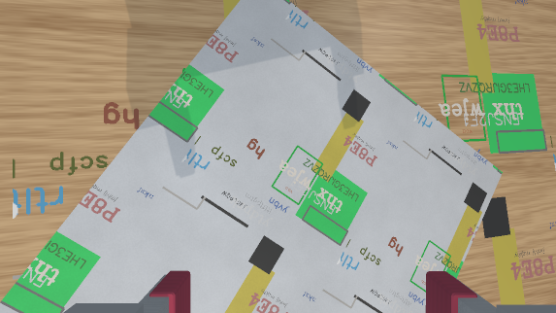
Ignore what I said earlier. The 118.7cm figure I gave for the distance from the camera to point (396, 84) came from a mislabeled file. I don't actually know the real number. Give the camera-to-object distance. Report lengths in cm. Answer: 20.8
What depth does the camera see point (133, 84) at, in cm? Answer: 16.5
